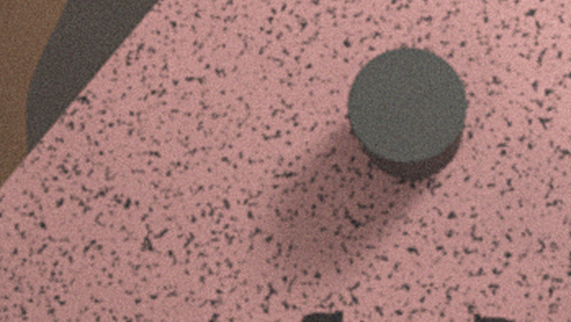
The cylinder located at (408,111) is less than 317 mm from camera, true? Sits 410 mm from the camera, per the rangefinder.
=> no
